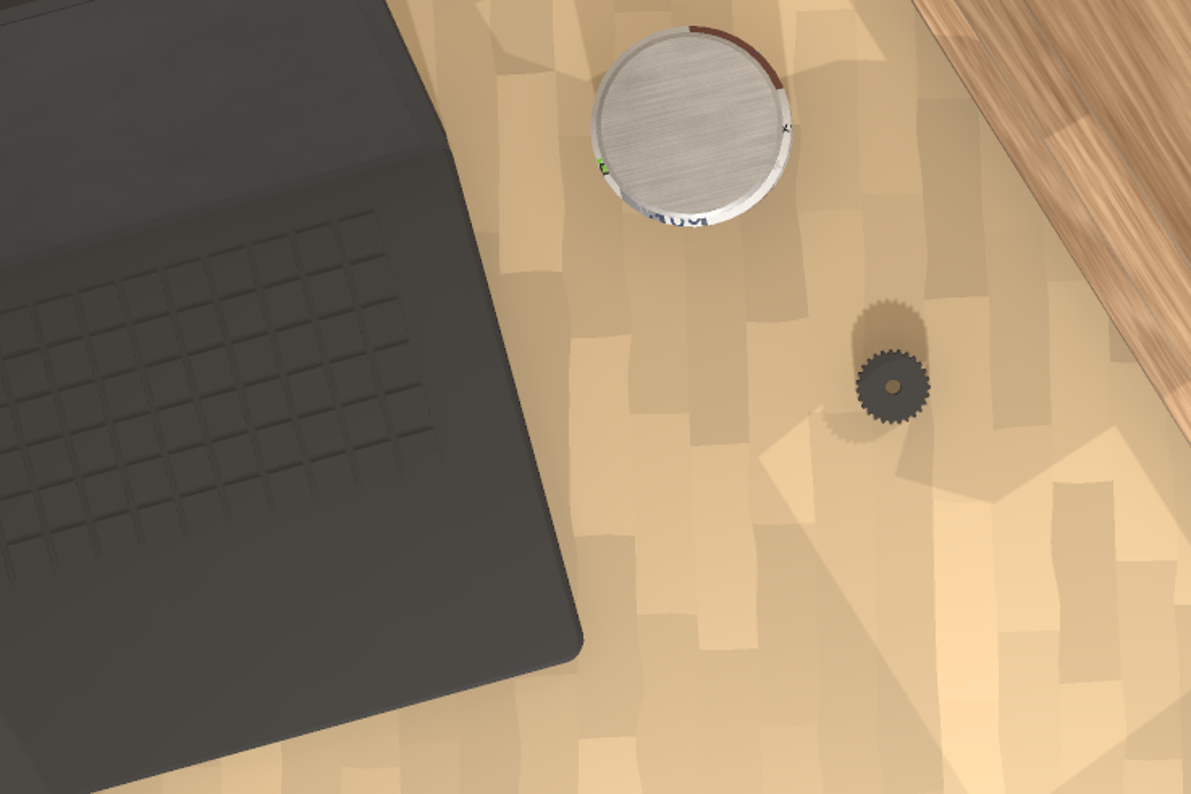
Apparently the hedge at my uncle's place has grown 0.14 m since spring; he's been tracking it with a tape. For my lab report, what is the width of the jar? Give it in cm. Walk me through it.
Depth ~ 164.2 cm
Opposite edges: (597, 157), (784, 95)
Span in pixels = sqrt((784 - 597)**2 + (157 - 95)**2) = 197 px
Focal length ~ 4160 px
True span = depth * span in pixels / focal length = 164.2 * 197 / 4160 = 7.8 cm
